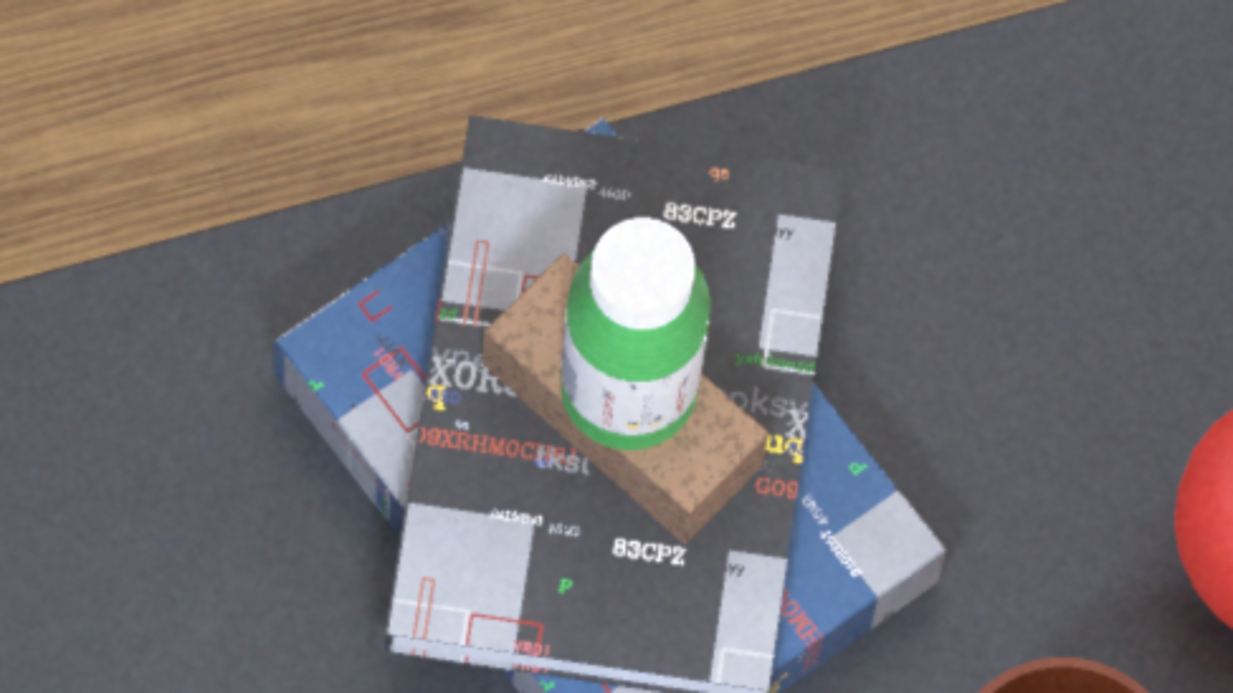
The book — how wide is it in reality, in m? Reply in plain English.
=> 0.12 meters wide.
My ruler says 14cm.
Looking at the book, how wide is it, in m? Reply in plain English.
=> It's 0.14 meters, as stated.
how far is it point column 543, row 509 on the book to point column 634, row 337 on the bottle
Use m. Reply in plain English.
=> 0.14 meters
